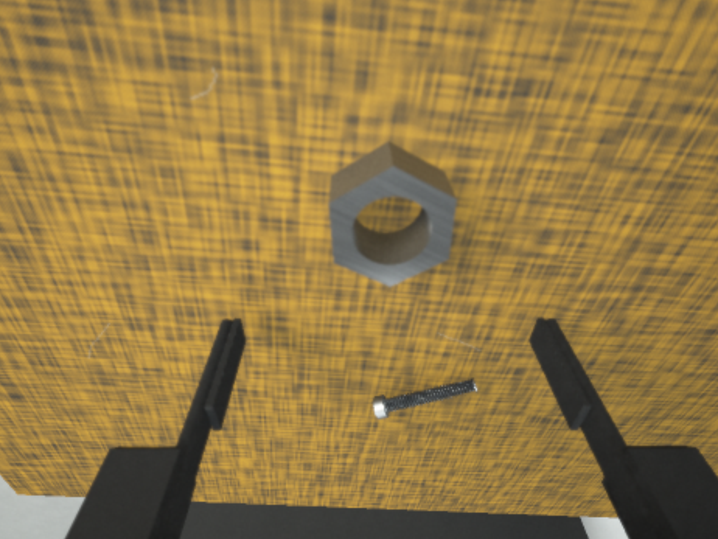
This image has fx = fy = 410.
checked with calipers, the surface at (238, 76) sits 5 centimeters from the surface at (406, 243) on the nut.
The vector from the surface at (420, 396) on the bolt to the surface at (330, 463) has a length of 6 centimeters.
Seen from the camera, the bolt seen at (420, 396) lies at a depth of 14 centimeters.
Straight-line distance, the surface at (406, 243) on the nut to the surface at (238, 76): 5 centimeters.
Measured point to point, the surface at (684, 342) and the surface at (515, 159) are 9 centimeters apart.
